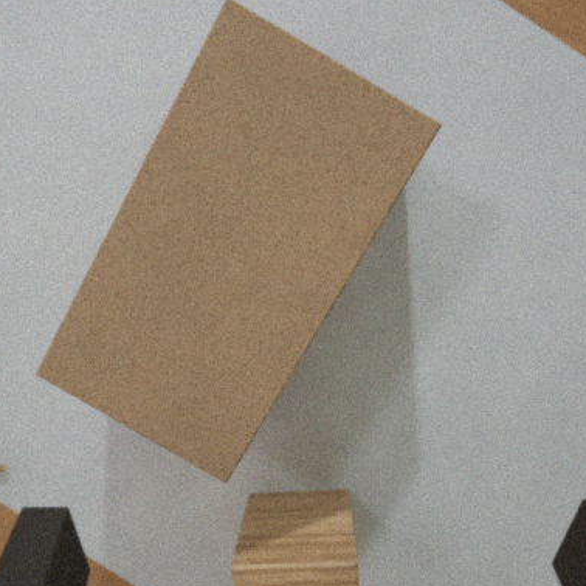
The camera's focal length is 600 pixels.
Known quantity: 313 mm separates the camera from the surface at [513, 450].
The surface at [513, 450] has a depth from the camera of 313 mm.
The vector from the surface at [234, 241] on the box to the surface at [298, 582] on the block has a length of 144 mm.
